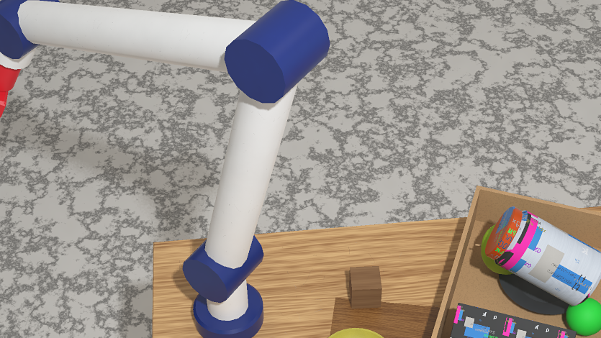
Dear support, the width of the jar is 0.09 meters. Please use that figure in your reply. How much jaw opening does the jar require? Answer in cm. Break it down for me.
Actual size ≈ 9.0 cm (given)
Answer: 9.0 cm
